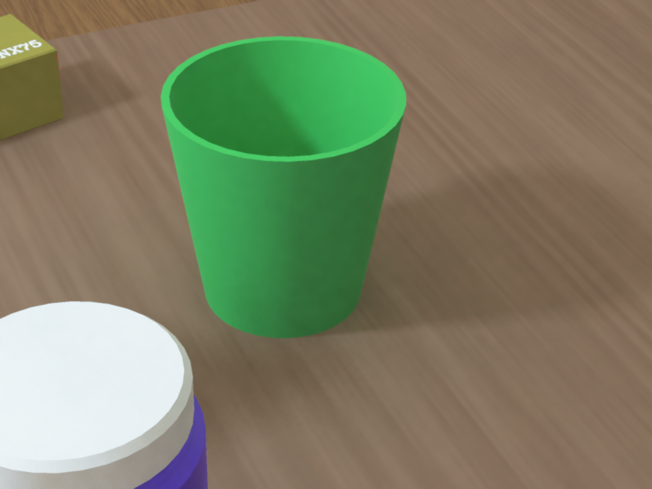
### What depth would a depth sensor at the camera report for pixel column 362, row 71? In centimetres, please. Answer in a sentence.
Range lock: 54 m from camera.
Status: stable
54 m can't be right. It looks like about 54.4cm.

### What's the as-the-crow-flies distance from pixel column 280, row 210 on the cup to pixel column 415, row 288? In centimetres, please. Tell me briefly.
Just about 9.4cm.

